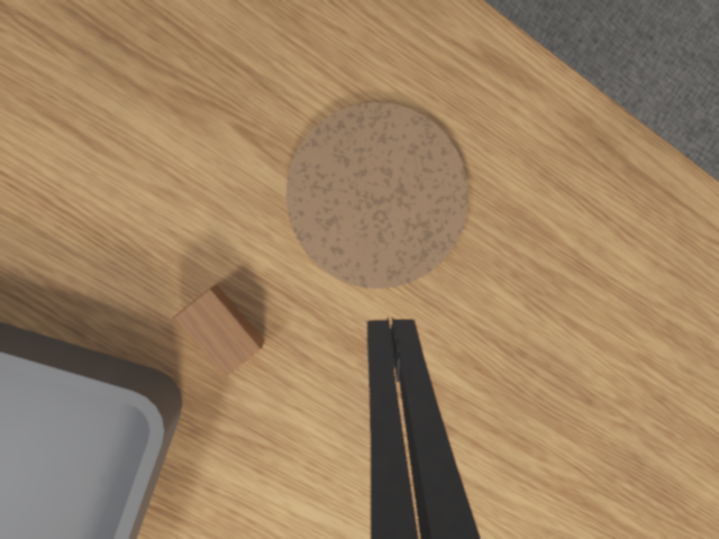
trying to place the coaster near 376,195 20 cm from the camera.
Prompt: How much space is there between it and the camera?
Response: 24.3 cm.

